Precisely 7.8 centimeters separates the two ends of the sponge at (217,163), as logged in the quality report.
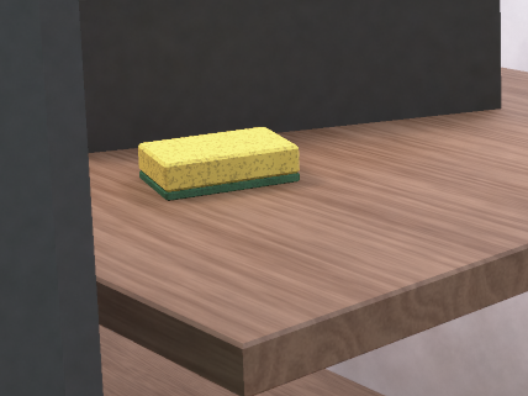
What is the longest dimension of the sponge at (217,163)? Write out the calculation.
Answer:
True span ≈ 7.8 cm (given)
No estimate is needed, so the answer is 7.8 cm.
